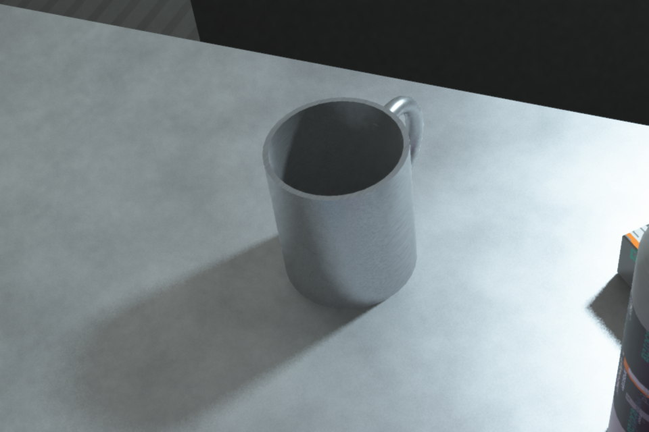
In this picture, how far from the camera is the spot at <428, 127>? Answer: 66.4 centimetres.
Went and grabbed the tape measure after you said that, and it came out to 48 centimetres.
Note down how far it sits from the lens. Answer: 48 centimetres.
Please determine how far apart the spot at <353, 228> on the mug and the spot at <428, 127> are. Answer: 11.4 centimetres.
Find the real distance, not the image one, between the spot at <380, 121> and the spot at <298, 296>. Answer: 7.7 centimetres.
